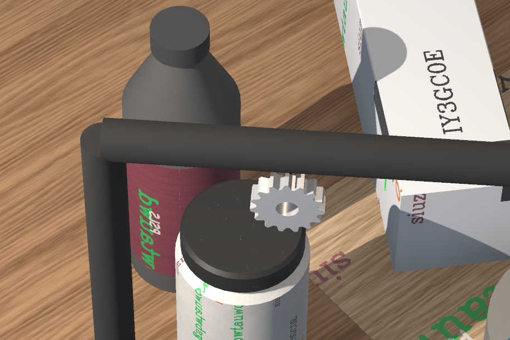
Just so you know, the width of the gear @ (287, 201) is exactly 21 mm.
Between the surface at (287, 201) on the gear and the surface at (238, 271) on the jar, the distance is 196 mm.
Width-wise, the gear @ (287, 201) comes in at 21 mm.
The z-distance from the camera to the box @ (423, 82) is 984 mm.
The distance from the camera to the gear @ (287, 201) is 670 mm.
